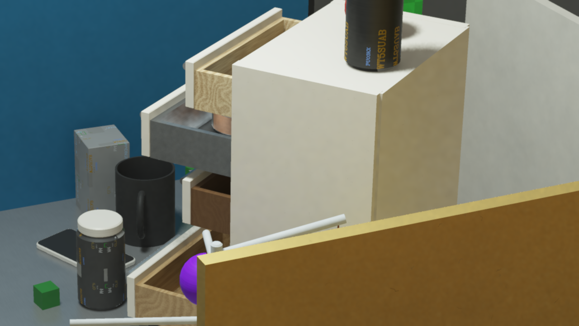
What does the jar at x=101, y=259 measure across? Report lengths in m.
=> Around 0.07 m.
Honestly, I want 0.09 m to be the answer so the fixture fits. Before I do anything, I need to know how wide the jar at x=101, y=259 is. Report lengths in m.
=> Around 0.07 m.
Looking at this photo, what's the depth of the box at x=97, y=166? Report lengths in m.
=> Around 2.67 m.
